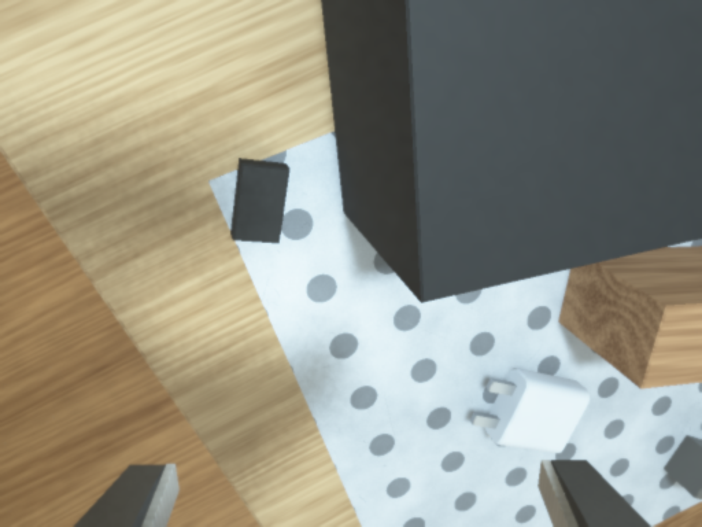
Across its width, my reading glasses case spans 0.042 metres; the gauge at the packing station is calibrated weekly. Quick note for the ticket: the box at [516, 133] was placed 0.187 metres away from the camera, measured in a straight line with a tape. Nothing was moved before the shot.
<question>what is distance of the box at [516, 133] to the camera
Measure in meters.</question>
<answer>0.187 metres</answer>
